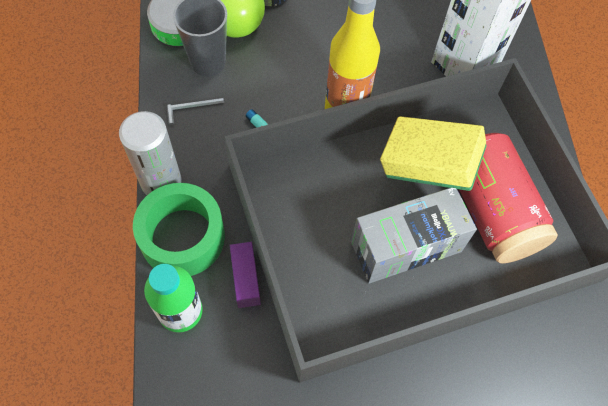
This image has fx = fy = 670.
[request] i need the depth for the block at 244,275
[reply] Around 31.2 inches.
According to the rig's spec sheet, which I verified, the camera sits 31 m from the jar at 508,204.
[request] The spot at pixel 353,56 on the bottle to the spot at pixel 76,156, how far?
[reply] About 51 inches, straight-line.
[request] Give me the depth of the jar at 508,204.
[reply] Roughly 30.9 inches. The 31 m figure must have the wrong number or unit.
